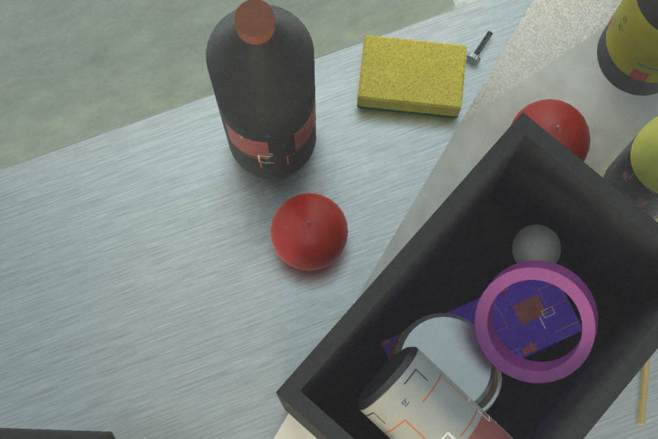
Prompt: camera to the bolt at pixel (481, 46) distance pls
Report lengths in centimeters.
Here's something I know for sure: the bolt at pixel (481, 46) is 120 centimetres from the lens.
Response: 120 centimetres.

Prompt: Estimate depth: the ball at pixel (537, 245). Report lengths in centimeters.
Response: 103.3 centimetres.

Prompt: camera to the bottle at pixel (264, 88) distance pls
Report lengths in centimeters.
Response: 94 centimetres.

